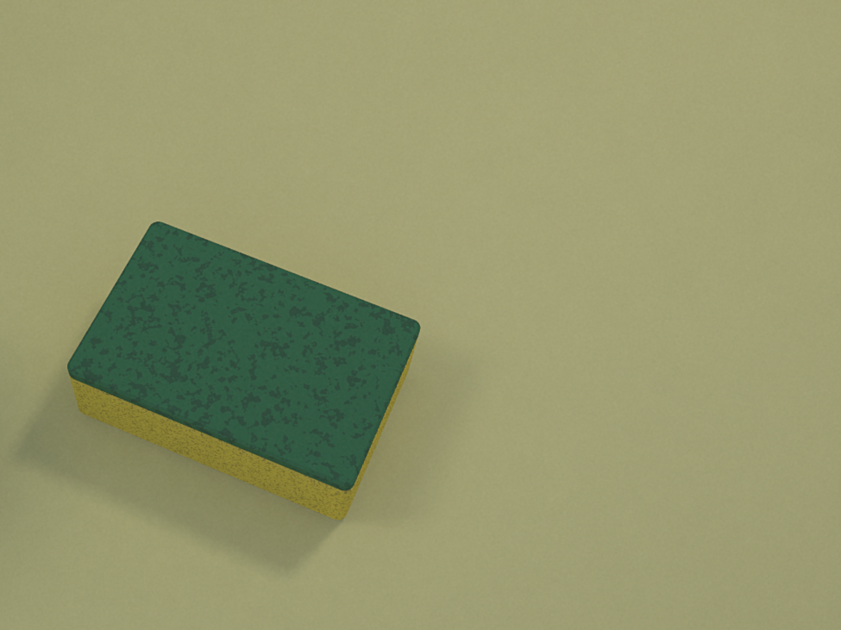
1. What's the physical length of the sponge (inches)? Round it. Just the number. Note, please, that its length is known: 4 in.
4
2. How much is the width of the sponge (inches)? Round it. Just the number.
3
